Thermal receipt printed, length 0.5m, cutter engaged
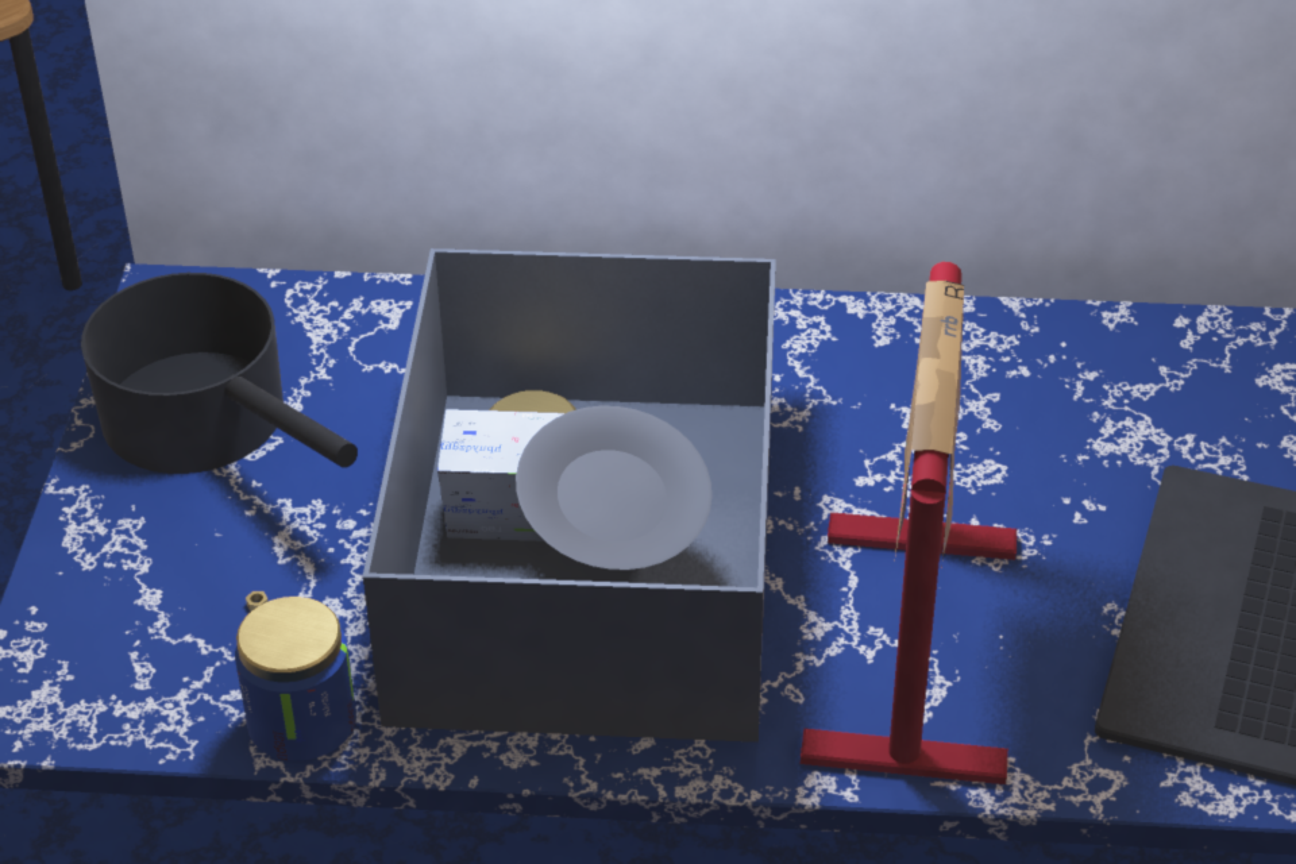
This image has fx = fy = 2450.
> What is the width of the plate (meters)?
0.16m.
